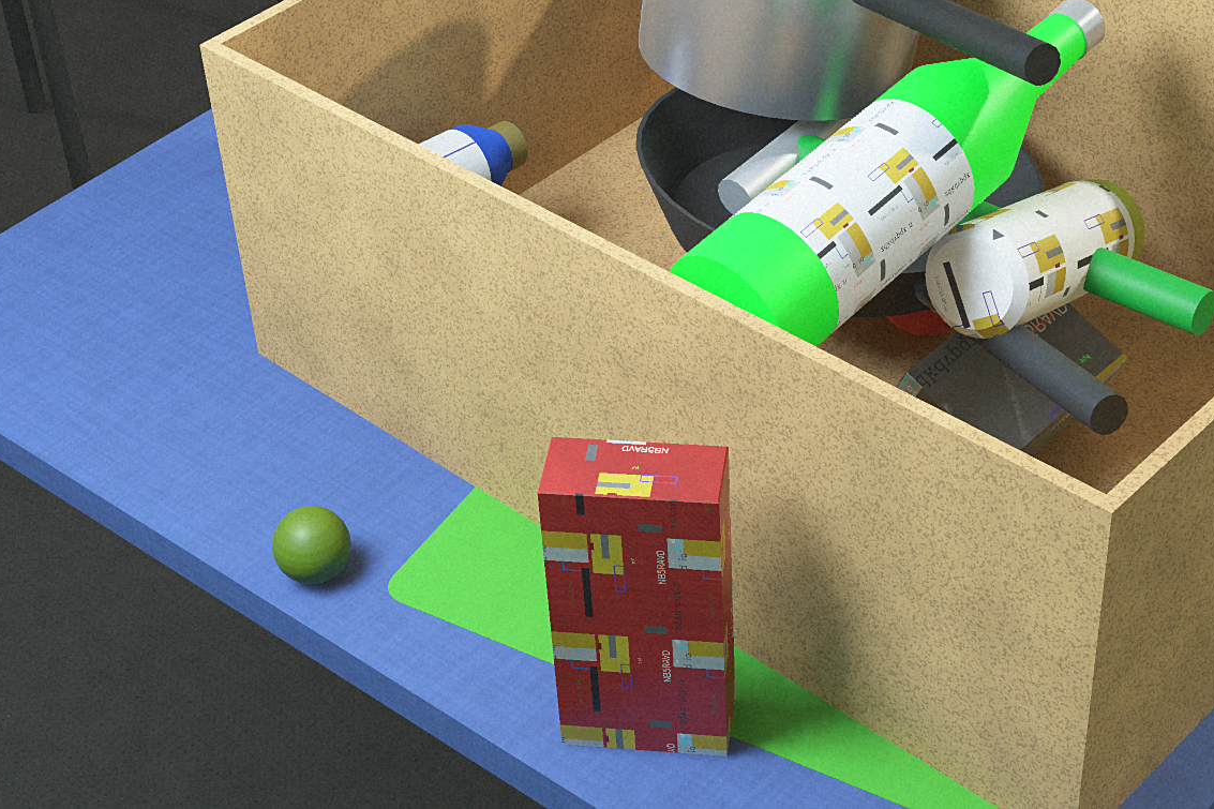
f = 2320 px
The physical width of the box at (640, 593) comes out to 8.8 centimetres.
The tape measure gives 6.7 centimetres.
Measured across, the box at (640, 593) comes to 6.7 centimetres.
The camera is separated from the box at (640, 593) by 83.5 centimetres.
